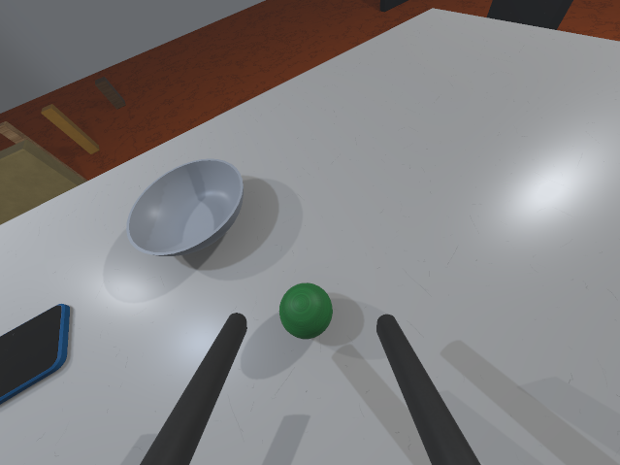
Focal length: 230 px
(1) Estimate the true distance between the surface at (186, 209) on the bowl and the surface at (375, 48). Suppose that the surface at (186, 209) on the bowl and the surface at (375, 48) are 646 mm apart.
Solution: 646 mm
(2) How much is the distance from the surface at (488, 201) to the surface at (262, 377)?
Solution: 369 mm
